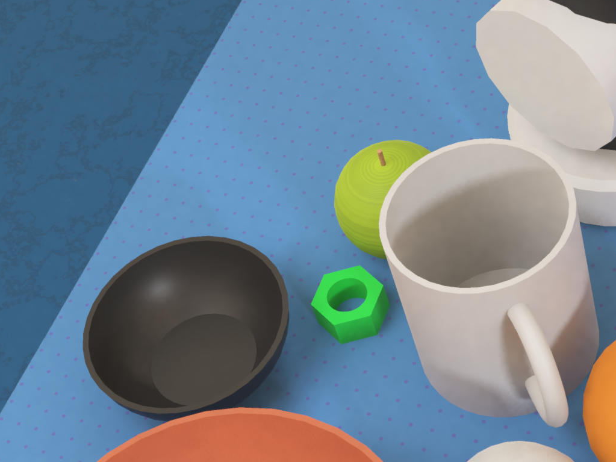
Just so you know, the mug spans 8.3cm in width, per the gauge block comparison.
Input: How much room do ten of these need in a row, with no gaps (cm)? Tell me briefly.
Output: That would be 83cm.
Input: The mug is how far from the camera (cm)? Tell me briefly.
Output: 78.1cm from the camera.
